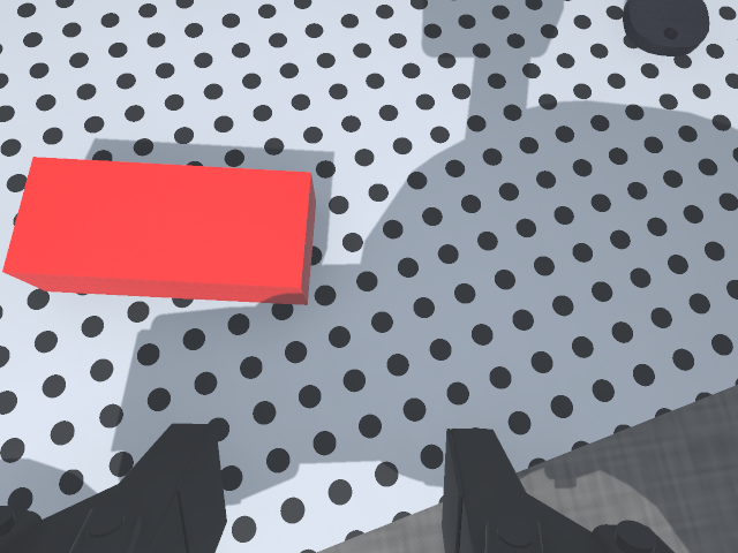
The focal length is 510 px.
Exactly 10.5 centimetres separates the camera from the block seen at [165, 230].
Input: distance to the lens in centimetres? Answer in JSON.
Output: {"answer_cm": 10.5}
